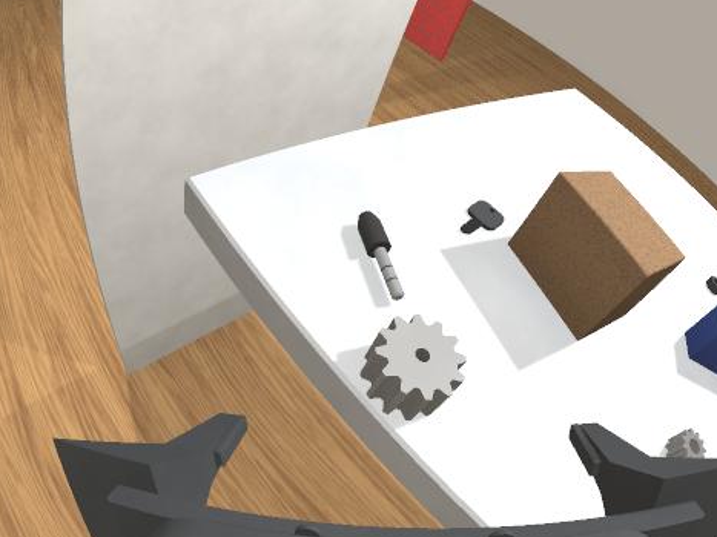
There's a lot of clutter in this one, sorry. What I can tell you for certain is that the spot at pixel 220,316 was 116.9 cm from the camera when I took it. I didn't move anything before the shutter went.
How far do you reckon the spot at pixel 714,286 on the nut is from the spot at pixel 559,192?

25.8 cm

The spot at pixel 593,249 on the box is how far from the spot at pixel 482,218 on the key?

8.6 cm

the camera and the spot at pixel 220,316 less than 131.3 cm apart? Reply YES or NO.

YES

